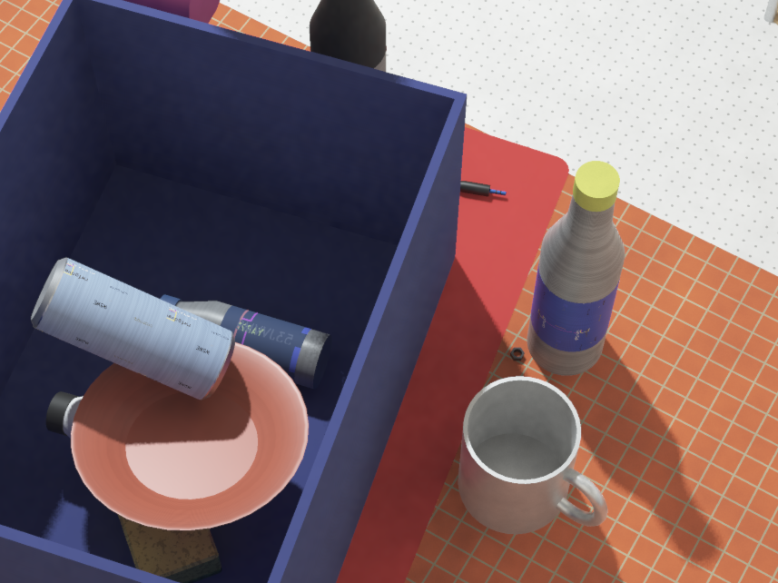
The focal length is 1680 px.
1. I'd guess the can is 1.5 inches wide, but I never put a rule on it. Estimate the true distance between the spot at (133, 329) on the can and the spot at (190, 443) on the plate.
3.7 inches
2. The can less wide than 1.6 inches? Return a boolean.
False
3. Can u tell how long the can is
5.3 inches
